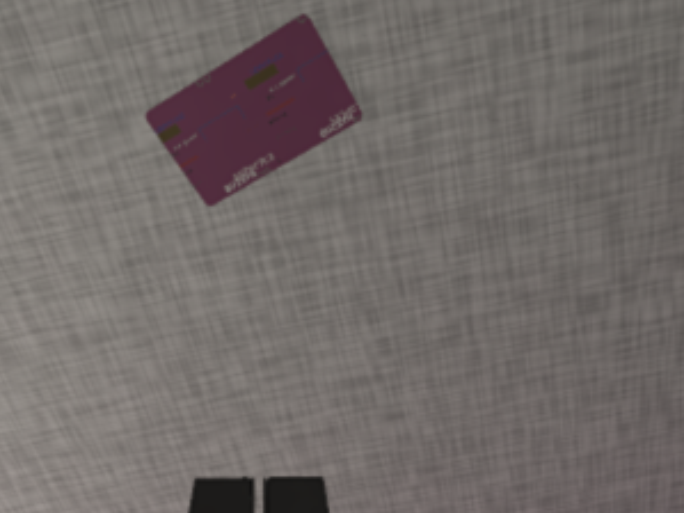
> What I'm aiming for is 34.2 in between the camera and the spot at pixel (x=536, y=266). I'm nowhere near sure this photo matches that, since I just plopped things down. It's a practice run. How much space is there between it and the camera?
Close to 13.9 in.
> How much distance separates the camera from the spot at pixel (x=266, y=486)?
That's 3.7 in.
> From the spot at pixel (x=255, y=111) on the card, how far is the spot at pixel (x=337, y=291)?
It comes to 4.1 in.
